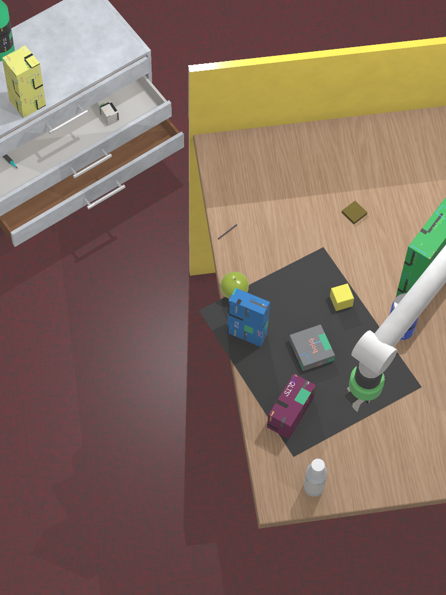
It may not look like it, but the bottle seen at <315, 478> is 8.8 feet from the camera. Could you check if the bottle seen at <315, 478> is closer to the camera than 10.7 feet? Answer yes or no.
yes
